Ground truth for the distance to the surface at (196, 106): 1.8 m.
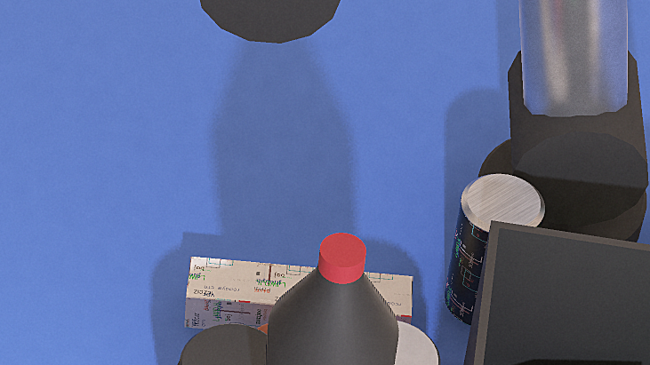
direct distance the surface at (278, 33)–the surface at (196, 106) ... 0.25 m.
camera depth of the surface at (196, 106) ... 1.8 m.
